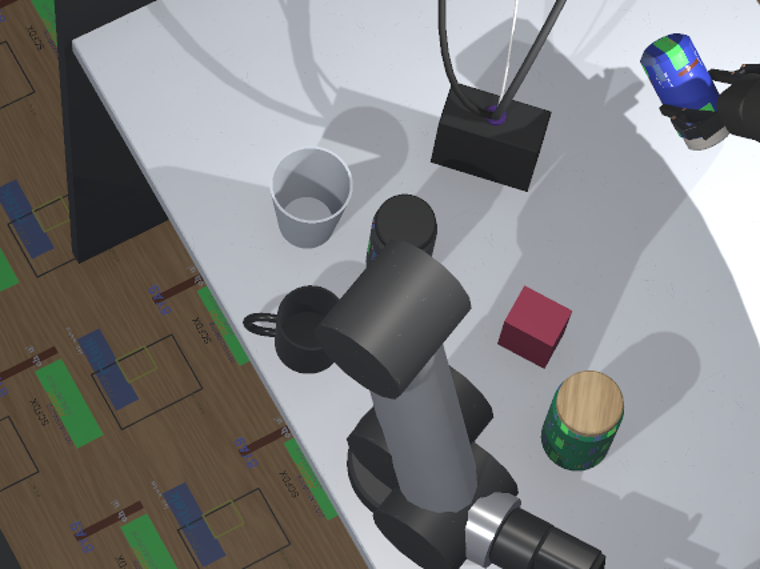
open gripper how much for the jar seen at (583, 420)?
0.08 m
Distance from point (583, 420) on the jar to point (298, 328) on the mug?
0.36 m
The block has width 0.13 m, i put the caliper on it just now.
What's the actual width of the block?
0.13 m
